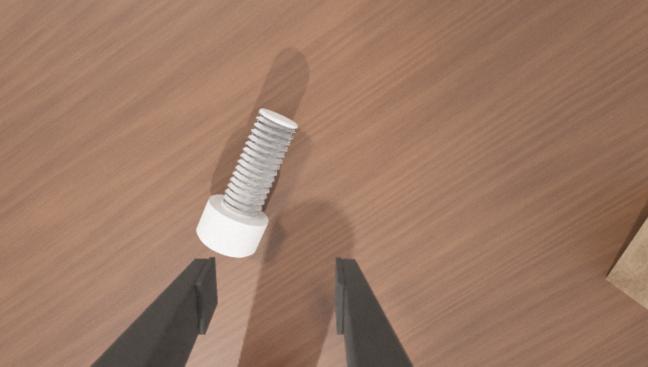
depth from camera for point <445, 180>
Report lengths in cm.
18.3

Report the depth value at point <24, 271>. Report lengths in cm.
18.8

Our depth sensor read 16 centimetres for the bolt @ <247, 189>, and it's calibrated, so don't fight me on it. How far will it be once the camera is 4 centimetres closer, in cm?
12

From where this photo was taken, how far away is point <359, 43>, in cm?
16.6

